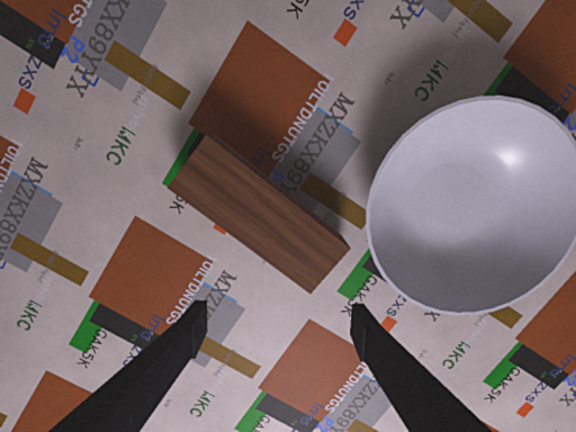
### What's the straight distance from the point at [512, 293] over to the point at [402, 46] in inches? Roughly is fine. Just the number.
9

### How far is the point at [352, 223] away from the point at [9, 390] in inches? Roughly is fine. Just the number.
15

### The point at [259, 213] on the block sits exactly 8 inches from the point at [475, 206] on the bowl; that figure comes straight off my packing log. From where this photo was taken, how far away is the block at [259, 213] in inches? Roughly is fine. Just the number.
10

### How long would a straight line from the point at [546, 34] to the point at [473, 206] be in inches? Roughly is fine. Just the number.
6

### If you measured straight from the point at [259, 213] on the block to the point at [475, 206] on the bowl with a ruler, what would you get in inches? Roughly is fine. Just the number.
8

